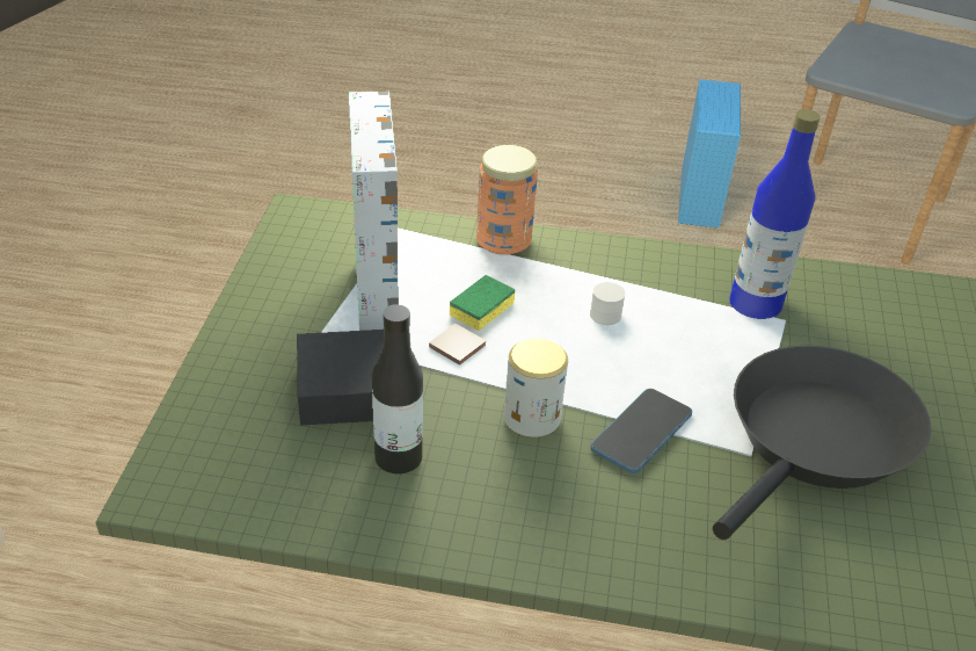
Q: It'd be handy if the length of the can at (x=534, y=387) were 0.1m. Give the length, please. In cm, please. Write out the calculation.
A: Distance from the camera ≈ 136.9 cm
Edge pixels: (531, 437), (539, 339)
Span in the image = sqrt((539 - 531)^2 + (437 - 339)^2) = 98 px
Focal length ≈ 1090 px
Real span = distance from the camera * span in the image / focal length = 136.9 * 98 / 1090 = 12.3 cm
